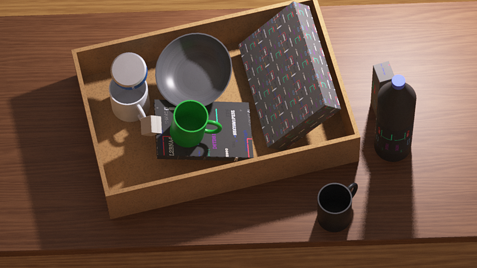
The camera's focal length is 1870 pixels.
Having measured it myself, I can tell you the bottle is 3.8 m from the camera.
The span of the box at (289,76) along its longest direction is 0.3 m.
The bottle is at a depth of 3.8 m.
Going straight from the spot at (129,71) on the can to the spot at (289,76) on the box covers 0.3 m.
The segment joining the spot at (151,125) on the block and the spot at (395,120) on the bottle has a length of 0.5 m.
